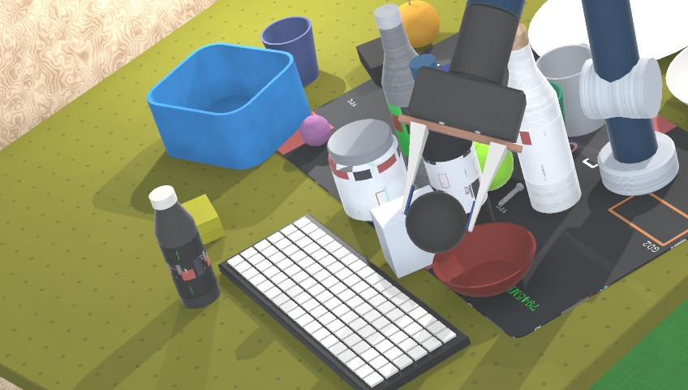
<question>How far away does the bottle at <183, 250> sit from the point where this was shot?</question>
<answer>2.35m</answer>
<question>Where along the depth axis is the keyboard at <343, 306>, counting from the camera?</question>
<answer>2.29m</answer>
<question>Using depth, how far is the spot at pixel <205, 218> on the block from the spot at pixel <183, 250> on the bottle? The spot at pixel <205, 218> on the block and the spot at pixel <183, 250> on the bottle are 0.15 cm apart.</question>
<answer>I think there's been a mix-up: it looks like 0.15m, not 0.15 cm.</answer>
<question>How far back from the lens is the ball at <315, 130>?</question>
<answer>2.59m</answer>
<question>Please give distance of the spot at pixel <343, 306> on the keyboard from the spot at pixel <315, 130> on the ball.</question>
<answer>0.37m</answer>
